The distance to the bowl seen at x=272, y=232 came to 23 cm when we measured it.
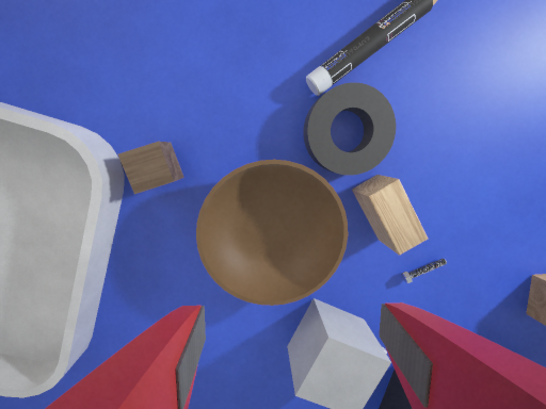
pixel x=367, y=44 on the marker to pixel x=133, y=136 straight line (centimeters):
18.2
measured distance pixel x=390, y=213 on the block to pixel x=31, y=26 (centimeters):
28.3
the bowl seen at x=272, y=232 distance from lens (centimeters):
23
